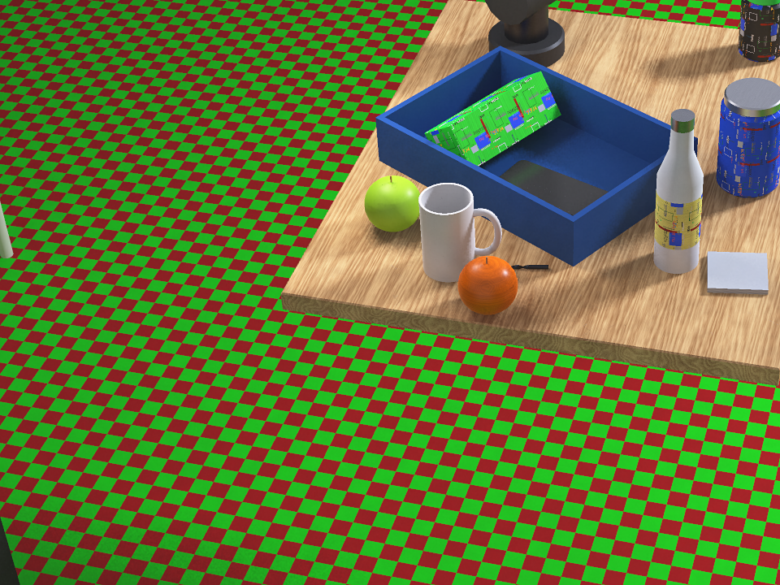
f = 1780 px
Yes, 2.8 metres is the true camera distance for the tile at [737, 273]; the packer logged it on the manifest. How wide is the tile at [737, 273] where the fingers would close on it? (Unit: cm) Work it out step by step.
Depth ≈ 280.0 cm (your figure)
Edges: (707, 272), (767, 273)
Span in pixels = √((767 − 707)² + (273 − 272)²) = 60 px
Physical span = depth × span in pixels / focal length = 280.0 × 60 / 1780 = 9.4 cm
